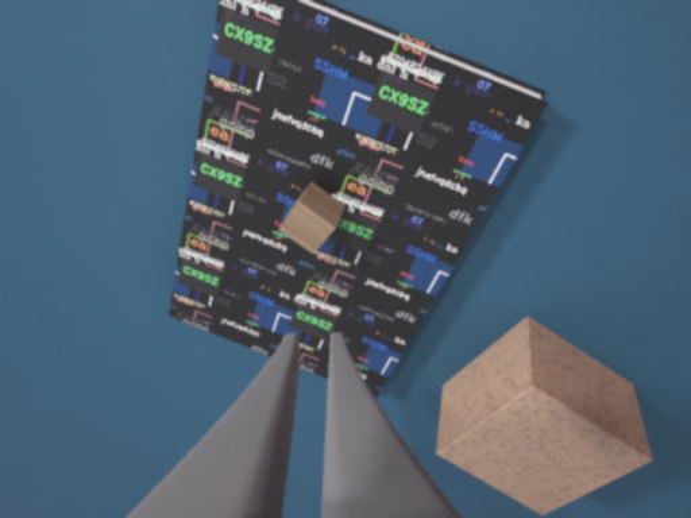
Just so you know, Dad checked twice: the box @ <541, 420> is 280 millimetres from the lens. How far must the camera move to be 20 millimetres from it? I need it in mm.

260 millimetres

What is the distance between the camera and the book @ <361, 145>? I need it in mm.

257 millimetres

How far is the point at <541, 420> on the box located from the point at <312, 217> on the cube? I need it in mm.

154 millimetres

